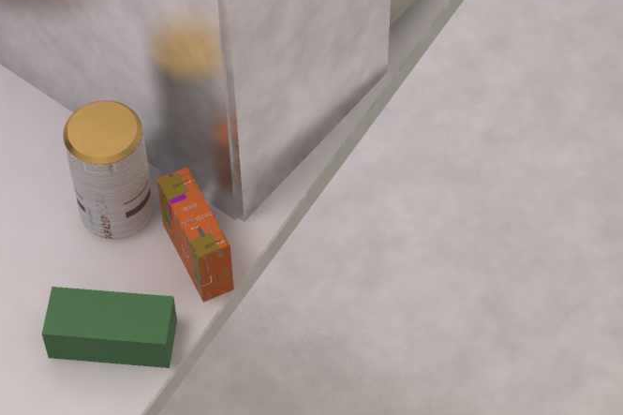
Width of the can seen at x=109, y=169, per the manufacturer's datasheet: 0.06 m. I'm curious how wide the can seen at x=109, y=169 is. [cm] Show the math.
True span ≈ 6.0 cm (from the question)
There's nothing to calculate: the width is 6.0 cm.
